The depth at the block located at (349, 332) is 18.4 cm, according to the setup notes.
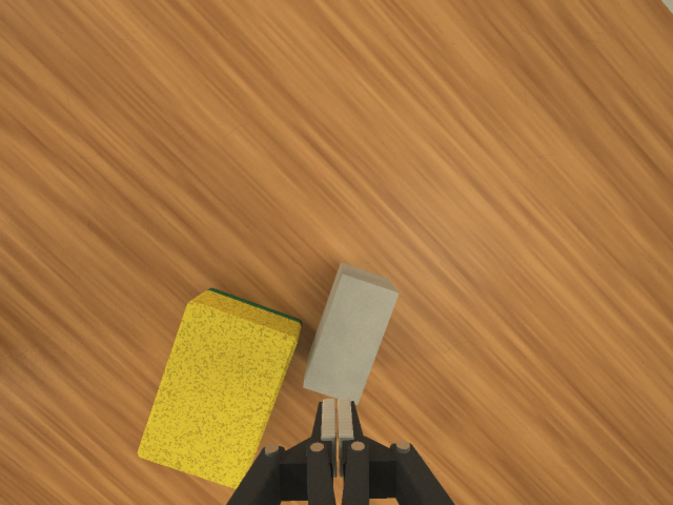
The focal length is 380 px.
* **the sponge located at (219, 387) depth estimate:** 19.2 cm.
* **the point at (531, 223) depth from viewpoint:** 21.7 cm.
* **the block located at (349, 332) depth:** 18.4 cm.
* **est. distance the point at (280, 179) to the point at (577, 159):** 16.9 cm.
